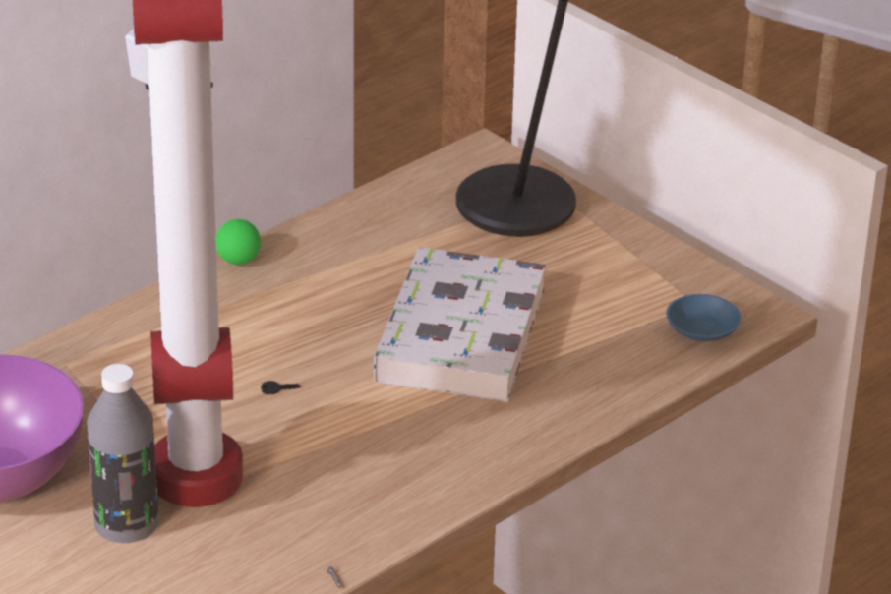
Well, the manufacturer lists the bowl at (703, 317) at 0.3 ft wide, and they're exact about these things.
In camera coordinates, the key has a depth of 10 ft.
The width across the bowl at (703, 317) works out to 0.3 ft.
